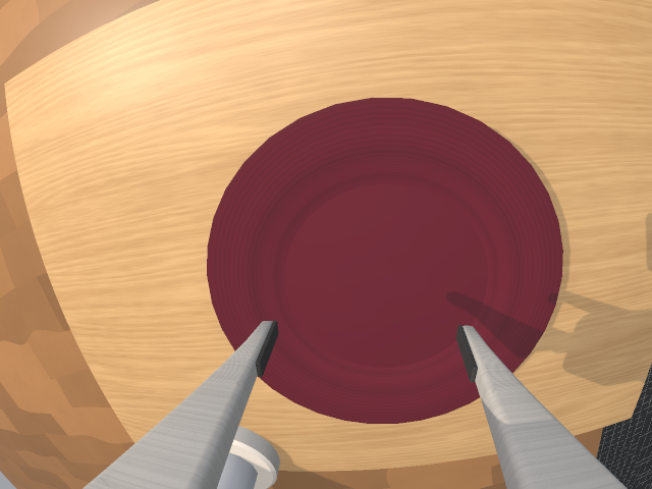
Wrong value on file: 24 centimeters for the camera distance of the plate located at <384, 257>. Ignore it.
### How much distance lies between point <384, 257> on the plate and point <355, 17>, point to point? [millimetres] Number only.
143

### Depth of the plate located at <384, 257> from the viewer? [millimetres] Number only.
224

